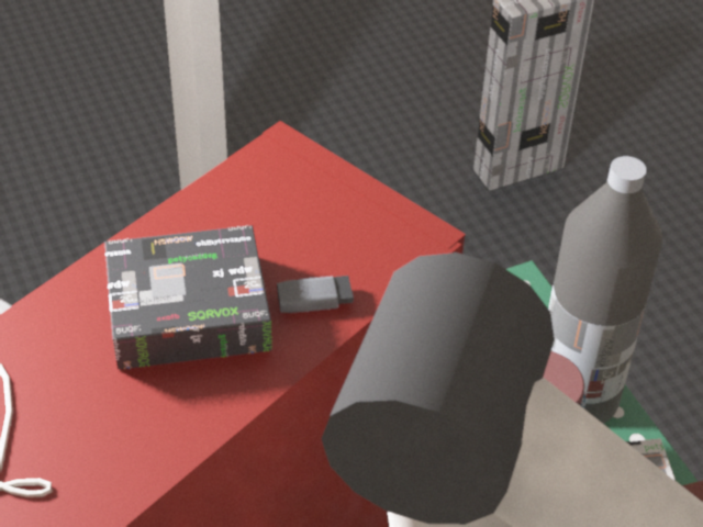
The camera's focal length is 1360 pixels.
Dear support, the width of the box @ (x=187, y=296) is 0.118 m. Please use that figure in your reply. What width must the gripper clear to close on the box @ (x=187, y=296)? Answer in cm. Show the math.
Real span ≈ 11.8 cm (your figure)
There's nothing to calculate: the width is 11.8 cm.
